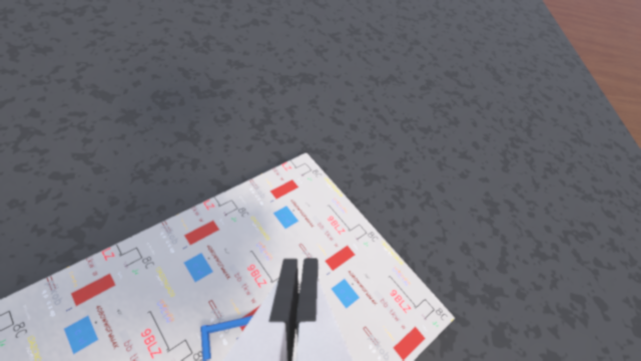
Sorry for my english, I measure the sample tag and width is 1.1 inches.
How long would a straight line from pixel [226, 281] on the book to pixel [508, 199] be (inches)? 9
